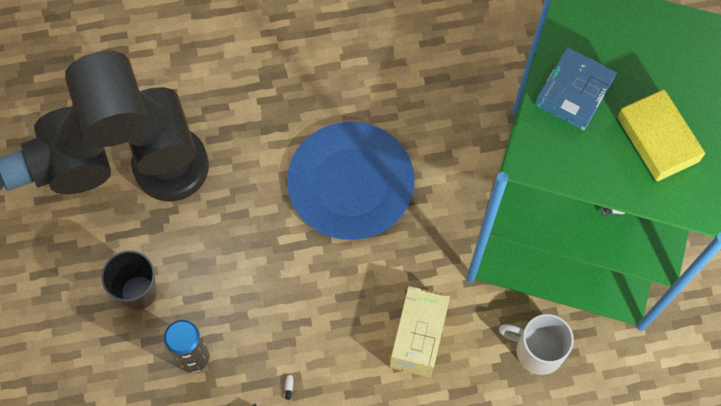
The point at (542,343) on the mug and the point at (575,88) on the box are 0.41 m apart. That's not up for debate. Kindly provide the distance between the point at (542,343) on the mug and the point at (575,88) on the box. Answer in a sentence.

The vector from the point at (542,343) on the mug to the point at (575,88) on the box has a length of 0.41 m.

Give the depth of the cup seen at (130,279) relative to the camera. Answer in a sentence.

The cup seen at (130,279) is at a depth of 1.48 m.

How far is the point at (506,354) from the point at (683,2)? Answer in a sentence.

Measured point to point, the point at (506,354) and the point at (683,2) are 0.58 m apart.

